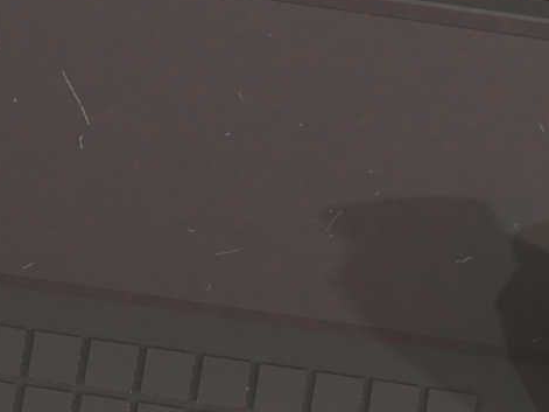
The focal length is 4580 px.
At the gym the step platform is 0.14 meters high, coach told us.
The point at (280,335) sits 1.53 meters from the camera.
